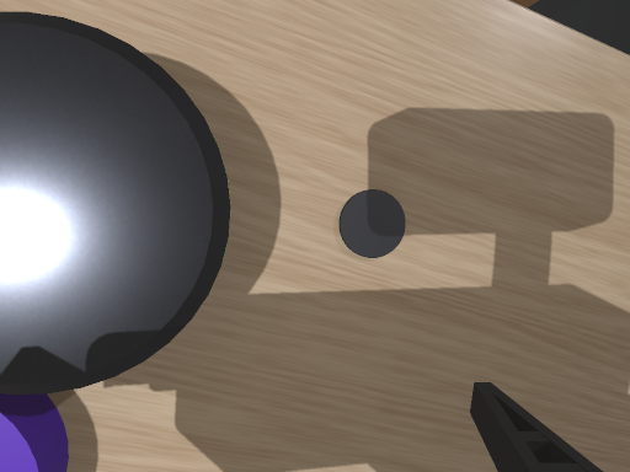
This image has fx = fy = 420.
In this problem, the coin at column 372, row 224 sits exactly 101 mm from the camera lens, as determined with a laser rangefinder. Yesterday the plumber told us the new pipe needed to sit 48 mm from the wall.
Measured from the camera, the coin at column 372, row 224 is 101 mm away.
